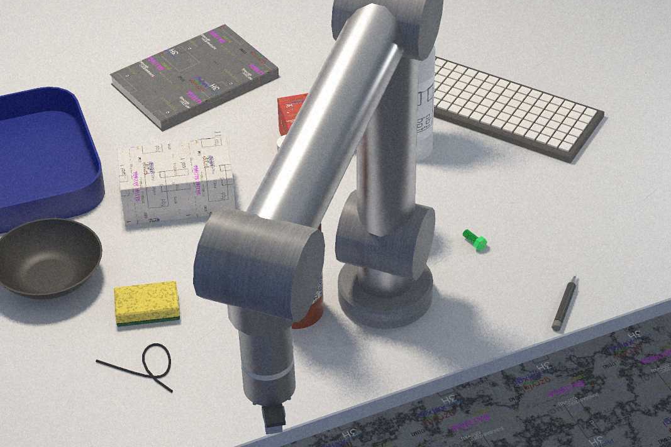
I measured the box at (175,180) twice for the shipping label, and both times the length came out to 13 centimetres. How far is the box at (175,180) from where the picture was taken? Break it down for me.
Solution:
Actual span = 13.0 cm (given)
Endpoints: (120, 186), (232, 174)
Span in the image = sqrt((232 - 120)^2 + (186 - 174)^2) = 113 px
Focal length: about 1660 px
Distance from the camera = focal length * actual span / span in the image = 1660 * 13.0 / 113 = 191.0 cm
